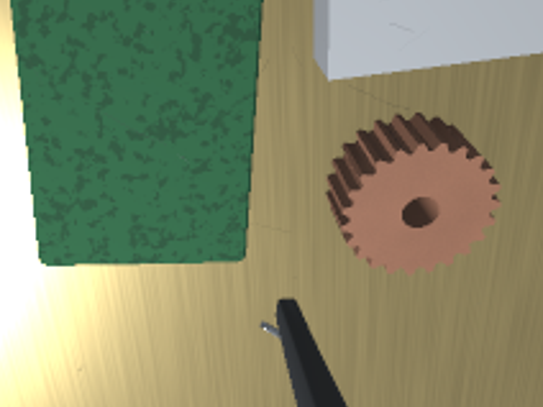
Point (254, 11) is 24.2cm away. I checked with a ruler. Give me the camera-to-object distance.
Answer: 24.2cm
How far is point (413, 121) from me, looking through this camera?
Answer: Approx. 32.5cm
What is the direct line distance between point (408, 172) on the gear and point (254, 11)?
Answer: Approx. 10.1cm
